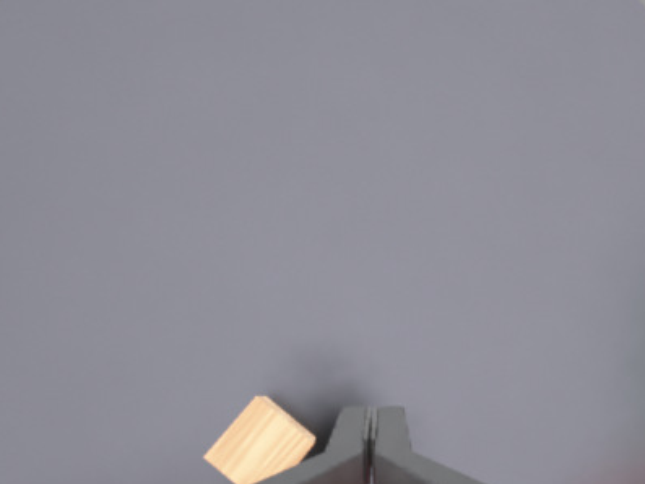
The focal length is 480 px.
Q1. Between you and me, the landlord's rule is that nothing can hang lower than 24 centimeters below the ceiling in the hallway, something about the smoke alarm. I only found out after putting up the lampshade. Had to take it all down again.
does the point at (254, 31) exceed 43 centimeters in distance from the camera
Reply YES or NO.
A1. NO

